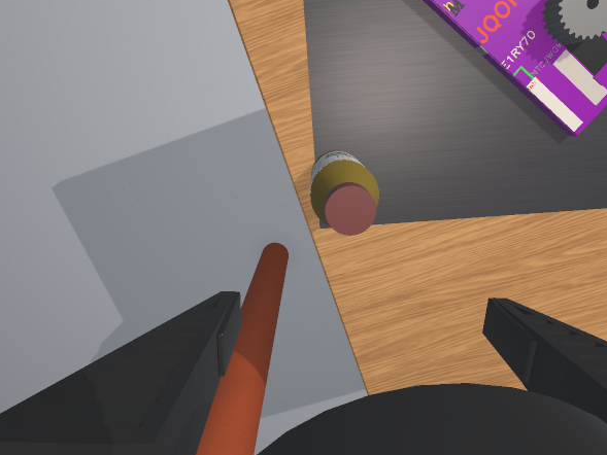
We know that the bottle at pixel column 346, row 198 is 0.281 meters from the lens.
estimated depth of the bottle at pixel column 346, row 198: 0.281 meters.
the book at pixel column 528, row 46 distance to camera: 0.396 meters.
